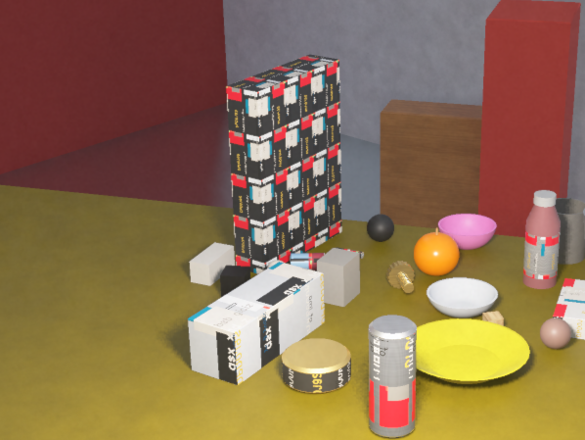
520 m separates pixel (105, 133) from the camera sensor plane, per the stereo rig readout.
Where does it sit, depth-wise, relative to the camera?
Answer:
520 m can't be right. It looks like about 523 cm.
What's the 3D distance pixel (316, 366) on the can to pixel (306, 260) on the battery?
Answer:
34 cm
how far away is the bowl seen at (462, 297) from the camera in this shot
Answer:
167 cm
